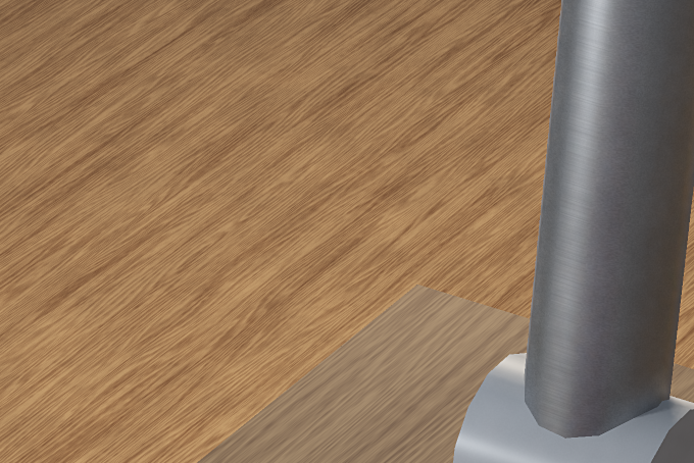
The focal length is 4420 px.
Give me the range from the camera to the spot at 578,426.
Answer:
Approximately 217 centimetres.
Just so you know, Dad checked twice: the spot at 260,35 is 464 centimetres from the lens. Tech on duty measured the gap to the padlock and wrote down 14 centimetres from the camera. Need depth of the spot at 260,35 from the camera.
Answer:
464 centimetres.
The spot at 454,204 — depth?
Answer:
Approximately 432 centimetres.
